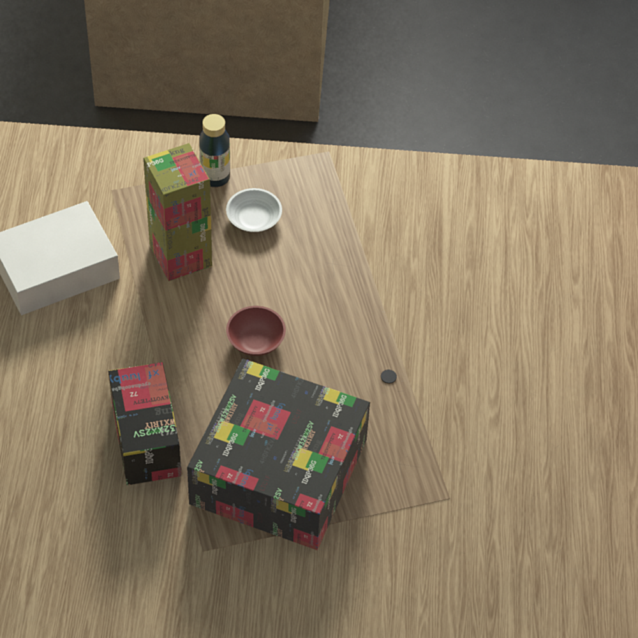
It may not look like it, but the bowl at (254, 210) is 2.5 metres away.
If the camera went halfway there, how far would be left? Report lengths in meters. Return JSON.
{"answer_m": 1.25}
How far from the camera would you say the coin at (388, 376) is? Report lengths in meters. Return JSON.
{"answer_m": 2.35}
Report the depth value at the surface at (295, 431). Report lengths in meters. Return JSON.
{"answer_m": 2.19}
